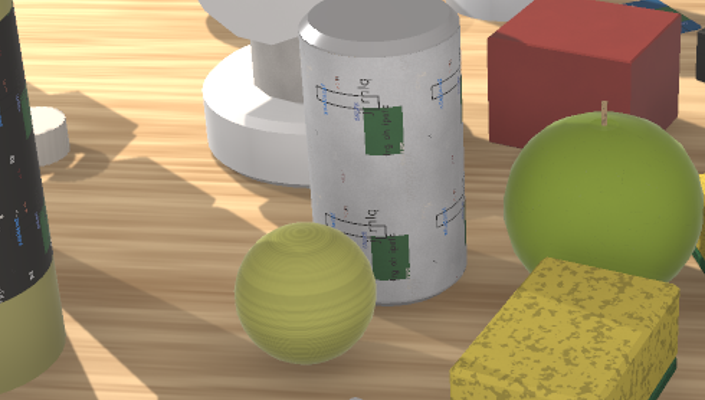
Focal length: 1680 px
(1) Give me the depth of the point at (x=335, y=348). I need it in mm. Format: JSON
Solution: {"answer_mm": 661}
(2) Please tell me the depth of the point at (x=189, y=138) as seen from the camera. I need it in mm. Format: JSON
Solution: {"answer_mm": 871}
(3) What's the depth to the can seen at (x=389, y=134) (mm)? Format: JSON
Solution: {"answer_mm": 673}
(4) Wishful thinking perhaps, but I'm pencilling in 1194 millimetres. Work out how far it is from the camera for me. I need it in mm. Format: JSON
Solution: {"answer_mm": 673}
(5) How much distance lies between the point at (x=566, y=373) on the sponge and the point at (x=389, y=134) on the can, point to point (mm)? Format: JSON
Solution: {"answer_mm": 132}
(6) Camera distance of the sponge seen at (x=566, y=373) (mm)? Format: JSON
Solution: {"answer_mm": 597}
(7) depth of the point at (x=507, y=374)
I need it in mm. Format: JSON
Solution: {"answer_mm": 598}
